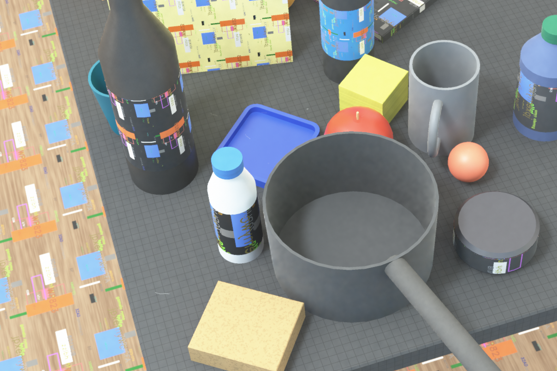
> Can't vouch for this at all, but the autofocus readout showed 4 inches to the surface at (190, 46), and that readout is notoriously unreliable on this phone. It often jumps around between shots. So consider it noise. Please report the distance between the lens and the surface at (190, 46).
Roughly 52.8 inches.
